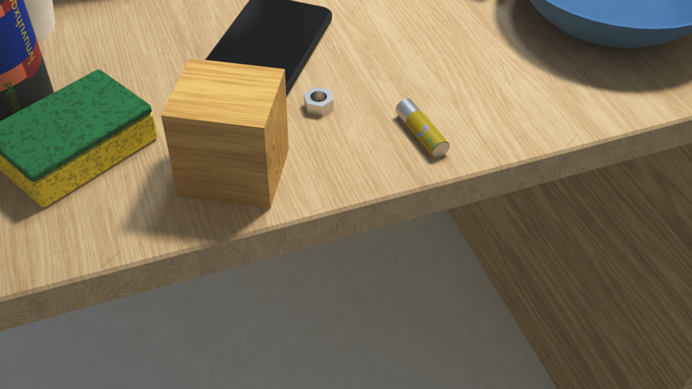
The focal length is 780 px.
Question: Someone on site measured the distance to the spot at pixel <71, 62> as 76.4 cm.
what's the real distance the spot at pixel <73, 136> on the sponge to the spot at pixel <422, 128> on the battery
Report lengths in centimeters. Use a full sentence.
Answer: A string stretched from the spot at pixel <73, 136> on the sponge to the spot at pixel <422, 128> on the battery would measure 29.4 cm.

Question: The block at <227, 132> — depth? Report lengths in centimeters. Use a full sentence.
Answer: In camera coordinates, the block at <227, 132> has a depth of 58.1 cm.

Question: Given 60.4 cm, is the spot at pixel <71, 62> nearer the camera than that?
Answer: no

